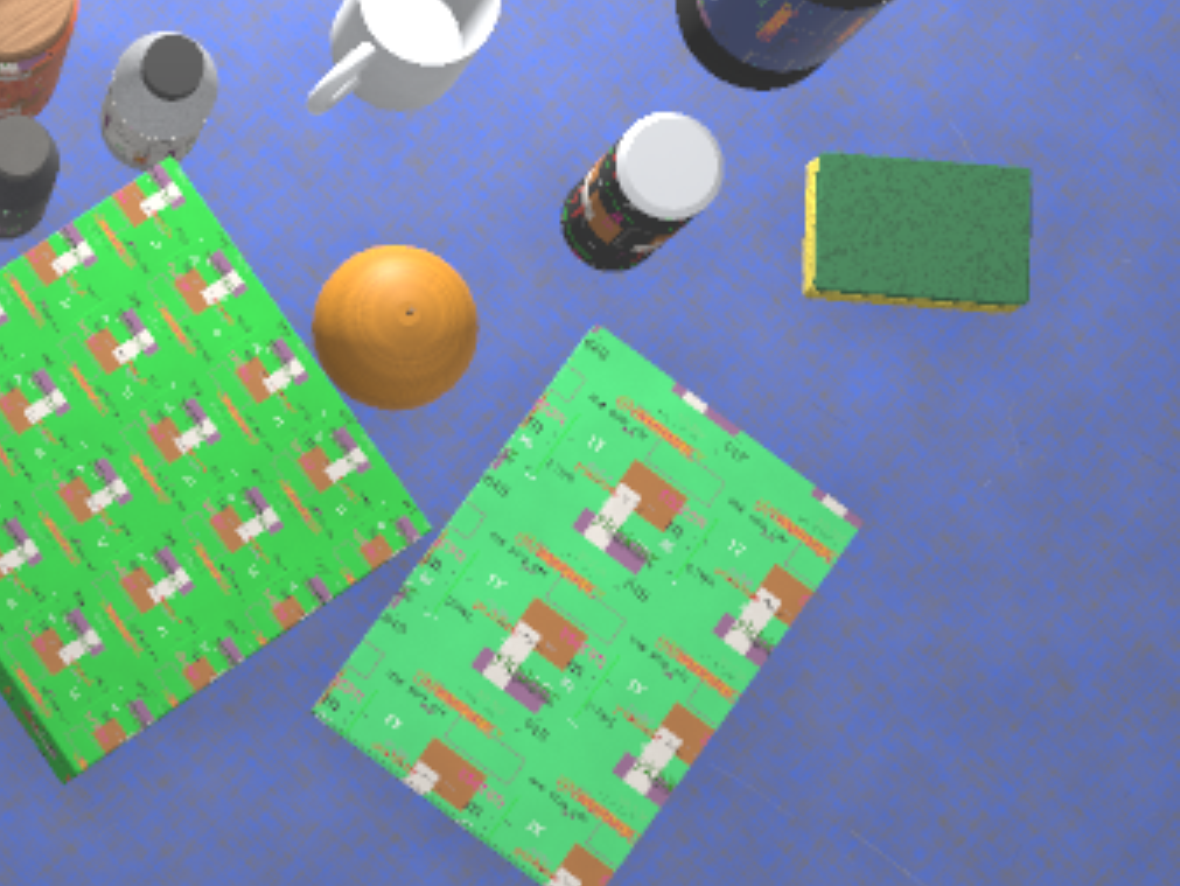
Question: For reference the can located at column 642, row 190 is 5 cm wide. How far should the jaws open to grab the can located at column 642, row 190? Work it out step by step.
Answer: True size = 5.0 cm (your figure)
There's nothing to calculate: the width is 5.0 cm.
